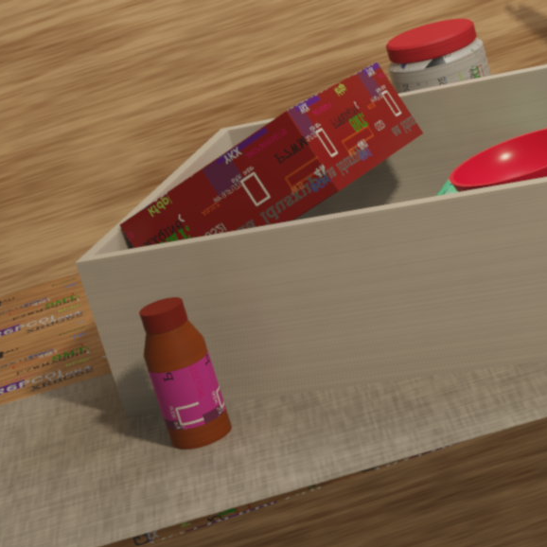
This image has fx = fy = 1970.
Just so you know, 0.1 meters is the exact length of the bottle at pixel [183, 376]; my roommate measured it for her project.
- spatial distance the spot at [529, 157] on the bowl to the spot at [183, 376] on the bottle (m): 0.29
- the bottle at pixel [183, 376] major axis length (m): 0.1
